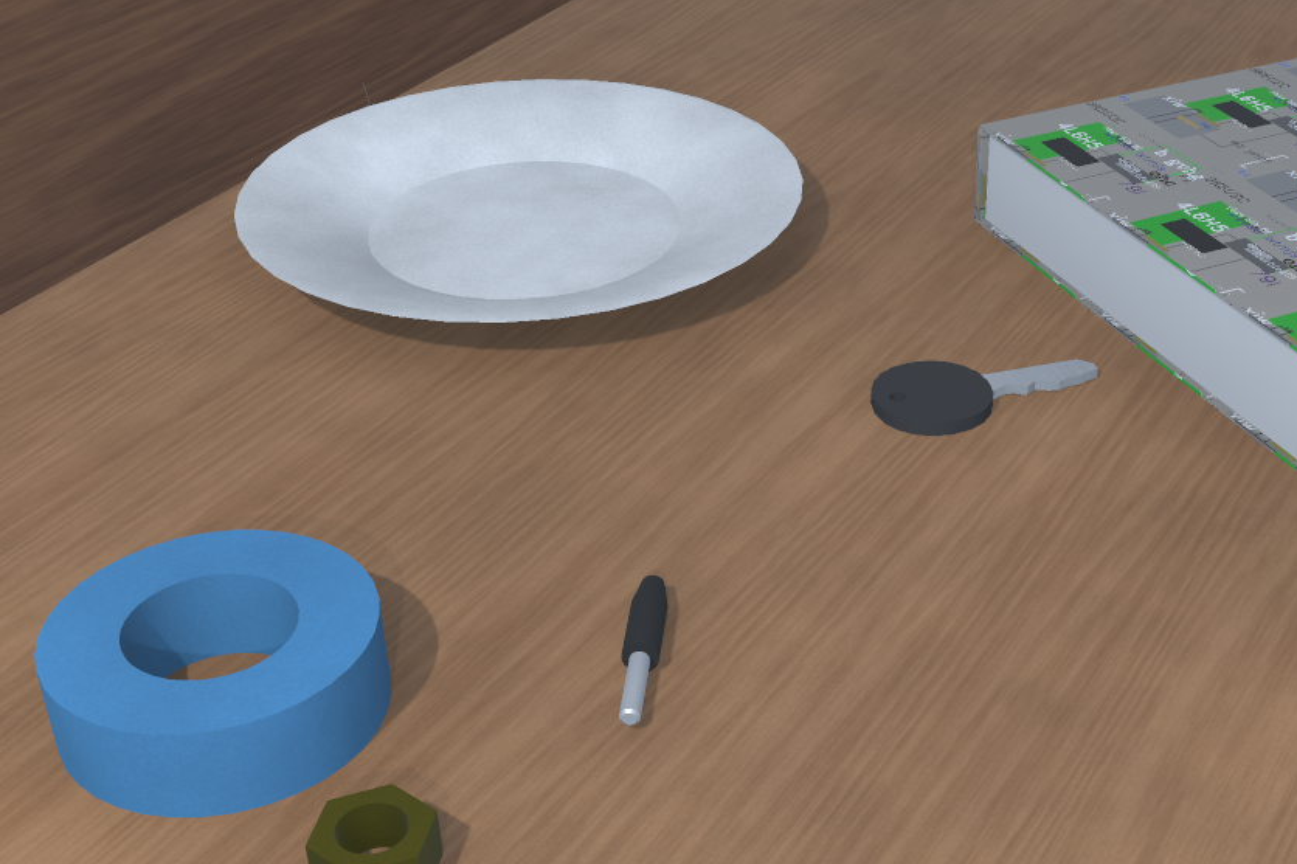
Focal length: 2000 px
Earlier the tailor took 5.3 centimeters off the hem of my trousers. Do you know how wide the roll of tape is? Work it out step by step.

Distance from the camera ≈ 35.7 cm
Edges: (48, 715), (384, 631)
Apparent span = √((384 - 48)² + (715 - 631)²) = 346 px
True span = distance from the camera · apparent span / focal length = 35.7 · 346 / 2000 = 6.2 cm
